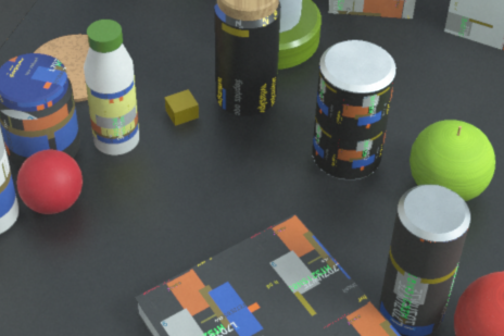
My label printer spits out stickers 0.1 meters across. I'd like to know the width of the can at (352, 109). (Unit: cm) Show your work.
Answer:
Depth ≈ 85.3 cm
Endpoints: (316, 106), (388, 113)
Apparent size = sqrt((388 - 316)^2 + (113 - 106)^2) = 72 px
Focal length ≈ 970 px
True size = depth * apparent size / focal length = 85.3 * 72 / 970 = 6.3 cm
